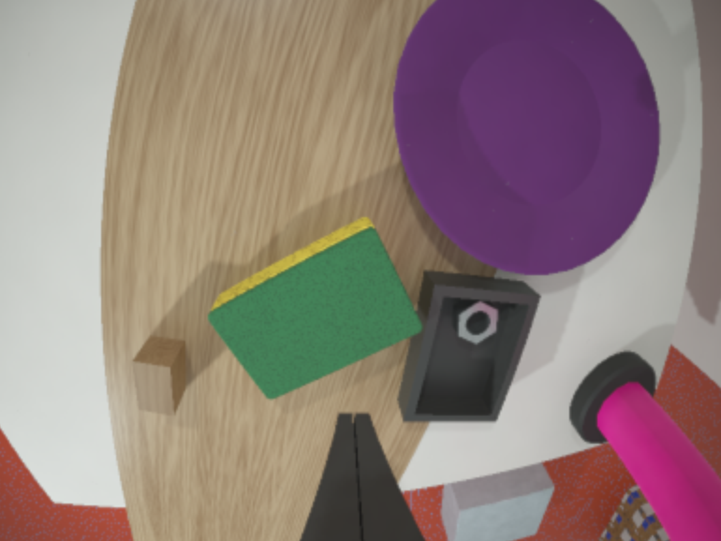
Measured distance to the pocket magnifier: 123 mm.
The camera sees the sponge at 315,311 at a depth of 212 mm.
